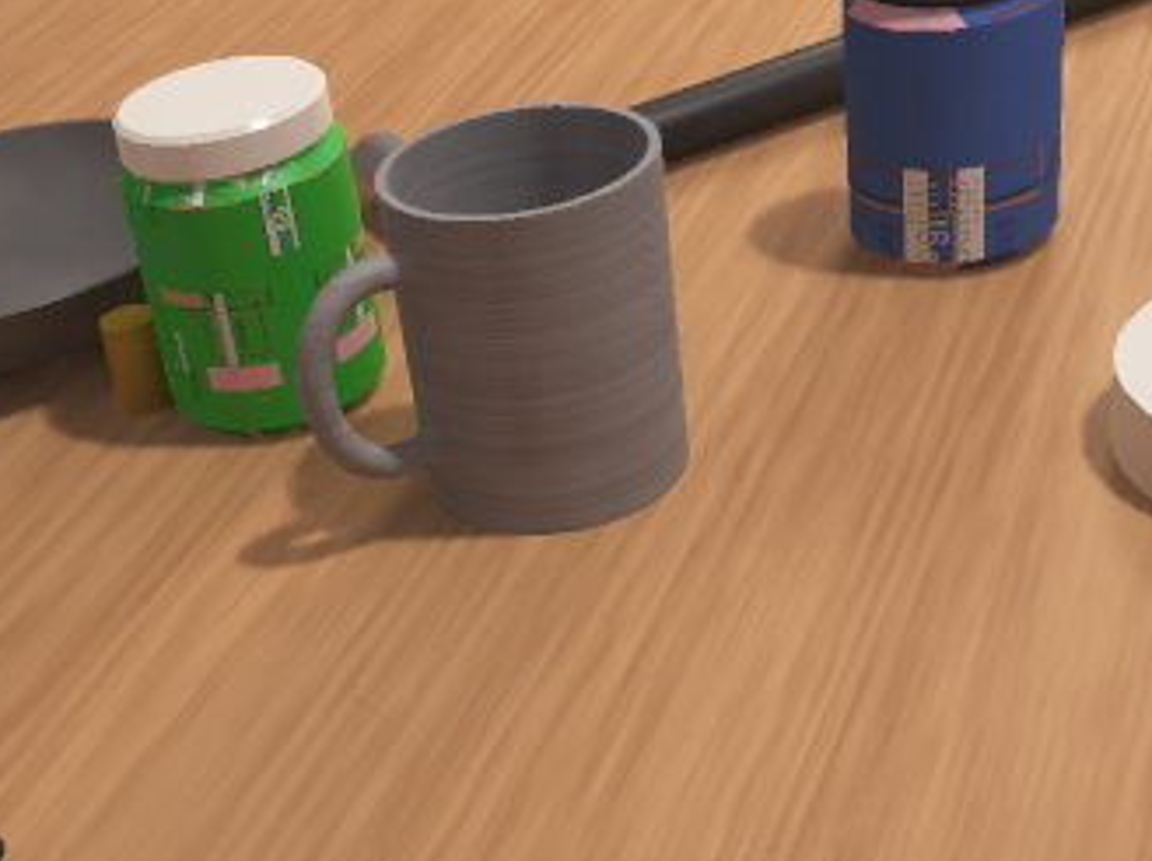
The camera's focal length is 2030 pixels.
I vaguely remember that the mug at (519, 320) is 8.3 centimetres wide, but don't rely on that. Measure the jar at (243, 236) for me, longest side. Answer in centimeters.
11.4

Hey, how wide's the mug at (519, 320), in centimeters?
10.2

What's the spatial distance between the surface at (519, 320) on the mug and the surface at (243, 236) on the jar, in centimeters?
10.8

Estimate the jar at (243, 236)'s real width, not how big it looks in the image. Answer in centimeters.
6.7

